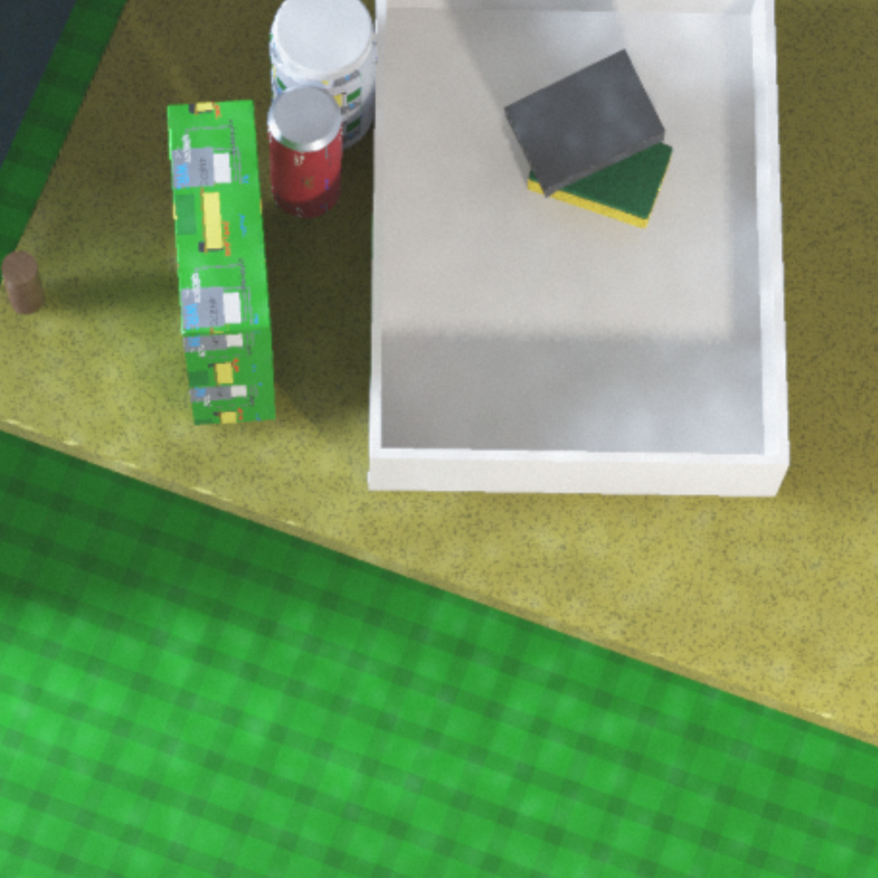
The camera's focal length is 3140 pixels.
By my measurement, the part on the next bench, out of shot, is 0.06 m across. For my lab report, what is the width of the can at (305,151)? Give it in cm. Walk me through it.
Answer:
Distance from the camera ≈ 228.3 cm
Opposite edges: (270, 152), (339, 152)
Span in the image = 339 − 270 = 69 px
Physical span = distance from the camera × span in the image ÷ focal length = 228.3 × 69 ÷ 3140 = 5.0 cm
